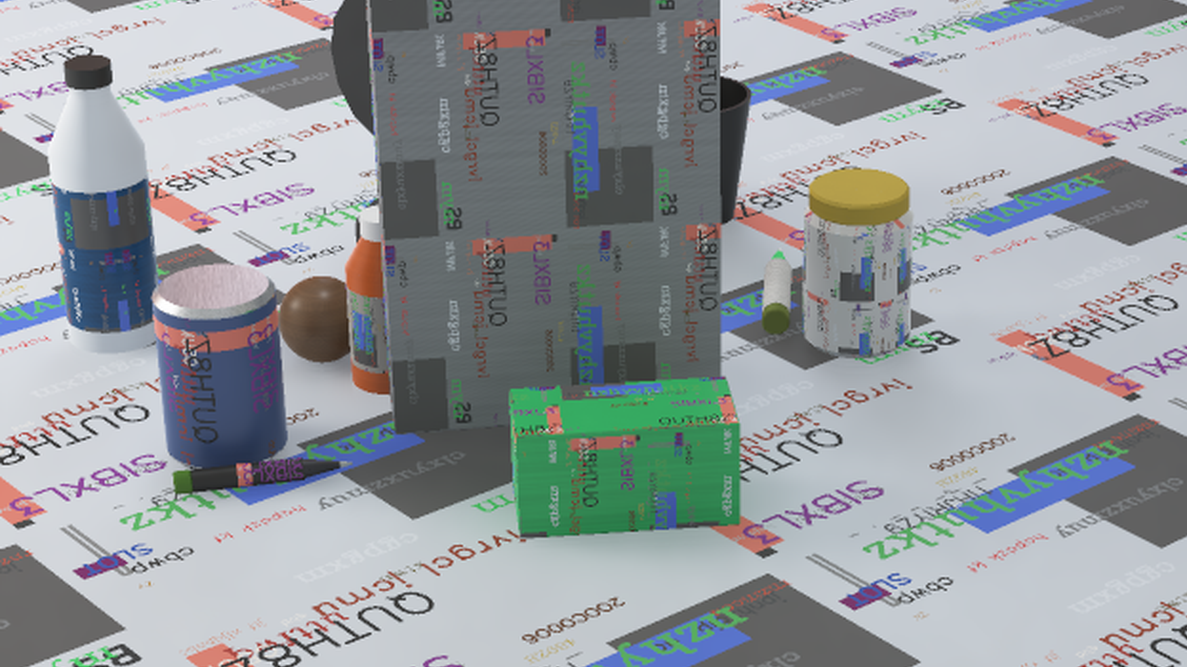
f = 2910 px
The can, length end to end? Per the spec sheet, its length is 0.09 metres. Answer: 0.09 metres
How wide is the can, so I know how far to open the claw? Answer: 0.05 metres
